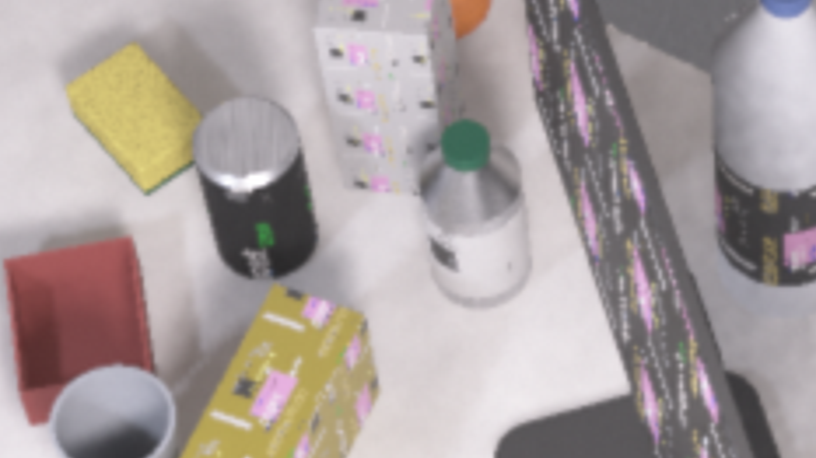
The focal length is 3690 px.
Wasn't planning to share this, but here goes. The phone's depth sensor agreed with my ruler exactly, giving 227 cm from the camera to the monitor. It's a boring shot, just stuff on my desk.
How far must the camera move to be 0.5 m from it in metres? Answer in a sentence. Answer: Going by the figure you gave, it's 1.77 m.
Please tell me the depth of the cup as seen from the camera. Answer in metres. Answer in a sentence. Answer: That's 2.24 m.
